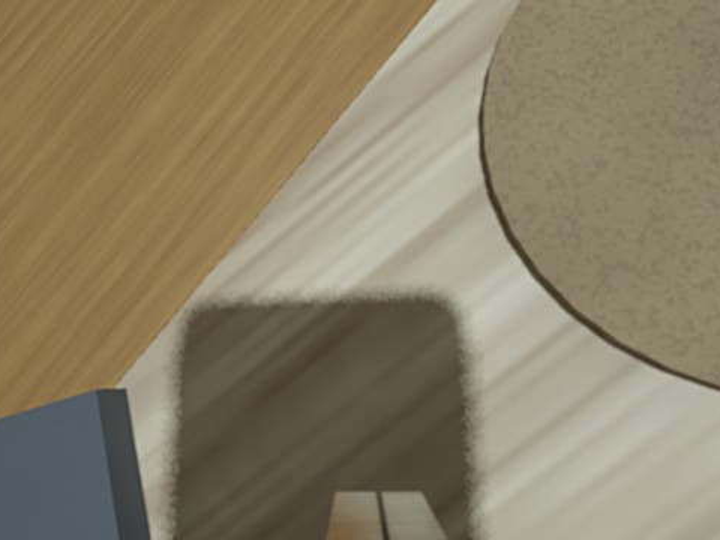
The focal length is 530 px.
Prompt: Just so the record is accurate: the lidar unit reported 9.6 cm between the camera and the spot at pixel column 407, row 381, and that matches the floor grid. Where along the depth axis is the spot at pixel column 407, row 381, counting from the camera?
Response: 9.6 cm

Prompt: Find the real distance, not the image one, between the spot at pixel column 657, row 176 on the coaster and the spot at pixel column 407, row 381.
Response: 5.4 cm

